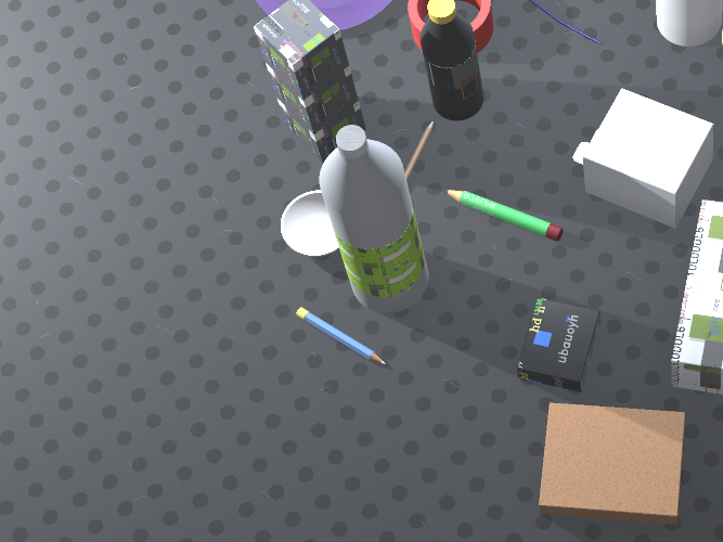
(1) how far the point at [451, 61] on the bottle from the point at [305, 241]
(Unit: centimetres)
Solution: 27 cm
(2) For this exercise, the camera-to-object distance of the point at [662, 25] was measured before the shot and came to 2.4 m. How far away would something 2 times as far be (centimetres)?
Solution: 480 cm
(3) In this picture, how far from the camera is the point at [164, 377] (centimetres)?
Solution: 231 cm
